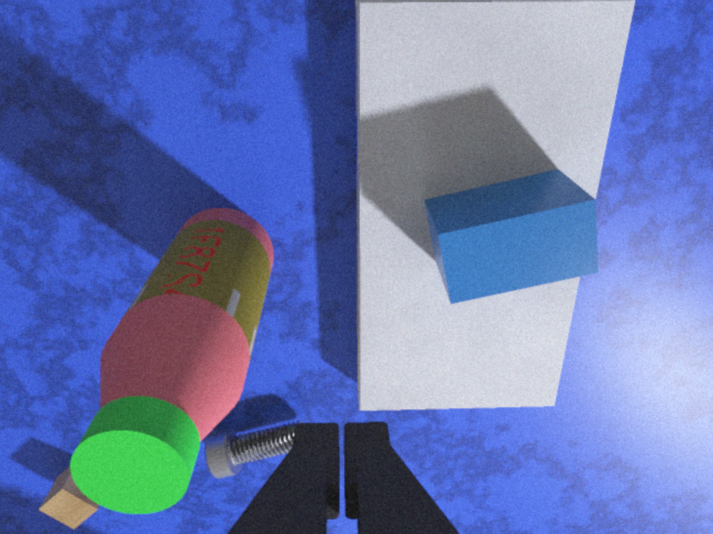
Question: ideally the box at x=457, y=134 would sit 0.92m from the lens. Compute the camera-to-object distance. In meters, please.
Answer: about 0.218m

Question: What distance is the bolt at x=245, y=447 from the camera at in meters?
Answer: about 0.297m

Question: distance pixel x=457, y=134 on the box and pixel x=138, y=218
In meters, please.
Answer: about 0.148m

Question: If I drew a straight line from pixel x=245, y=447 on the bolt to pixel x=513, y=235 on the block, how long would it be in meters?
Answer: about 0.187m

